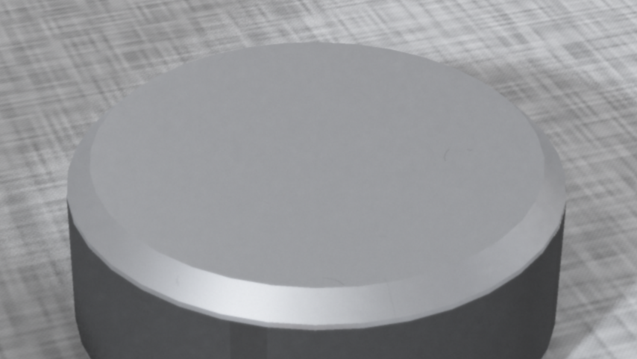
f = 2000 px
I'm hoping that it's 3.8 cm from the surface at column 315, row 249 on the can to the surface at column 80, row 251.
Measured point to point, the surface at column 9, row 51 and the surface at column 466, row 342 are 16 cm apart.
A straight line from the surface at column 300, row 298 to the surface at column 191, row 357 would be 2.2 cm long.
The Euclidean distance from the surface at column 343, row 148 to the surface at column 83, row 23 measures 12.5 cm.
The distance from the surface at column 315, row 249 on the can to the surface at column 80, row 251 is 4.1 cm.
